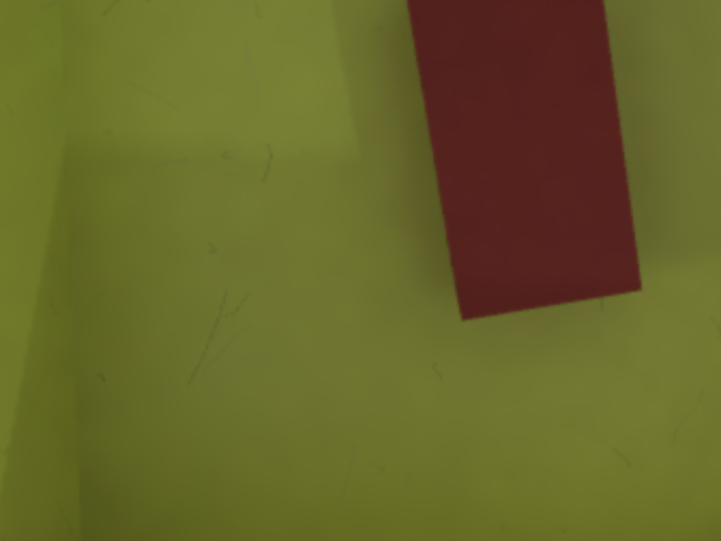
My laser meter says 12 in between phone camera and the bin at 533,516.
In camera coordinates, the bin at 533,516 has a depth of 12 in.
